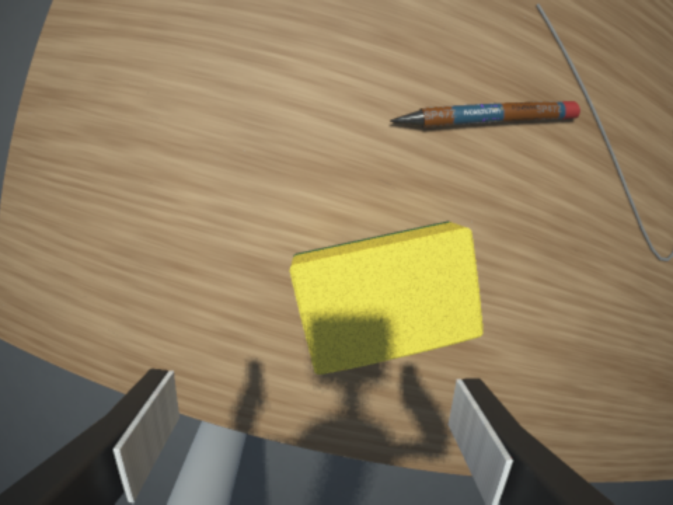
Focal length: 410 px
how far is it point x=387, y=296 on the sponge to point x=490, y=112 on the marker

13cm

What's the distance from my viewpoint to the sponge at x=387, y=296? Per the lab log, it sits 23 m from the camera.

Roughly 23cm. The 23 m figure must have the wrong number or unit.

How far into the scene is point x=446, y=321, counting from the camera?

Somewhere near 24cm.

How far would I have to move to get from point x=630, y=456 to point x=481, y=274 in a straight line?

It comes to 29cm.

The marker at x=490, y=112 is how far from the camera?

The camera is 24cm from the marker at x=490, y=112.

